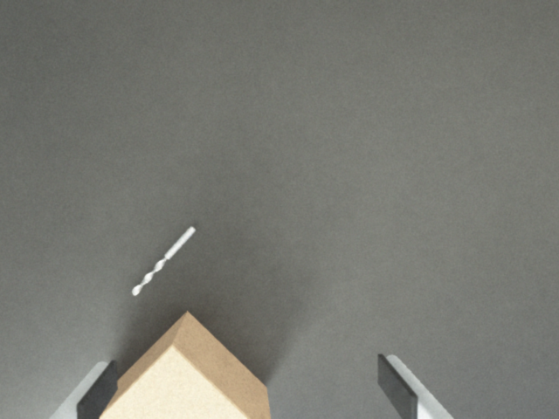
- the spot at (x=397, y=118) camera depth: 25 cm
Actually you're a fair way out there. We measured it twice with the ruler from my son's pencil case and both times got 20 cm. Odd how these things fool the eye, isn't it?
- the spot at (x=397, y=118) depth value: 20 cm
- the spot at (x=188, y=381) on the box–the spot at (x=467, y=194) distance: 18 cm
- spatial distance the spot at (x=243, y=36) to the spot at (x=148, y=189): 10 cm
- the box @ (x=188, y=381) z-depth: 15 cm
